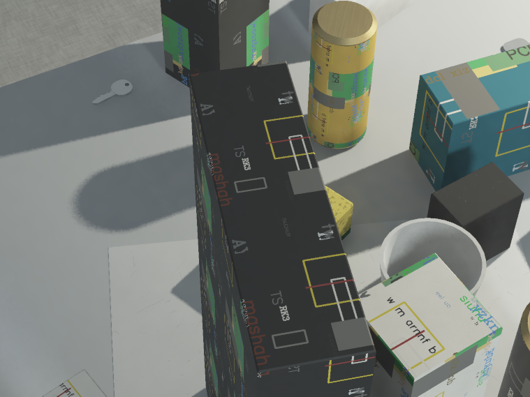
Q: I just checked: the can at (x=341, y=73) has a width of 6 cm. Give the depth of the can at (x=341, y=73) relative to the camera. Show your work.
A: Real size = 6.0 cm (given)
Edge pixels: (309, 73), (371, 76)
Size in the image = sqrt((371 - 309)**2 + (76 - 73)**2) = 62 px
Focal length ~ 1200 px
Distance = focal length * real size / size in the image = 1200 * 6.0 / 62 = 116.1 cm
